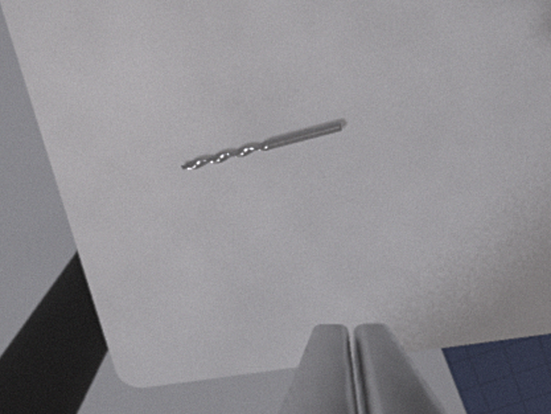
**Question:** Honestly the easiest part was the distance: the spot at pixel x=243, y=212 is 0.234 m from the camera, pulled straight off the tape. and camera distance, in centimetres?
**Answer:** 23.4

